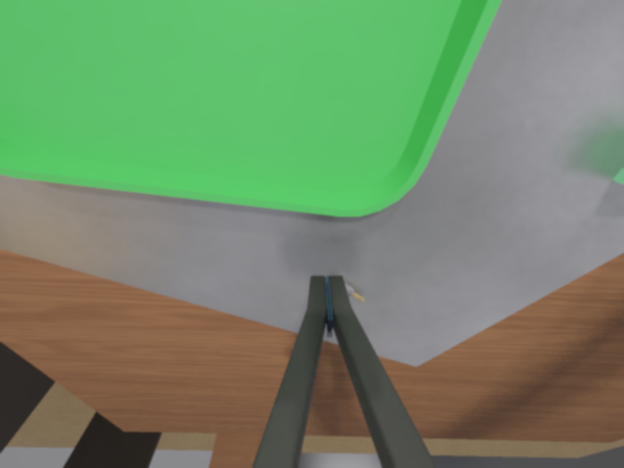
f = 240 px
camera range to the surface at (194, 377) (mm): 352
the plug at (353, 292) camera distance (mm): 217
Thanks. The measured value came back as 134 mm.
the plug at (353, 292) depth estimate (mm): 134
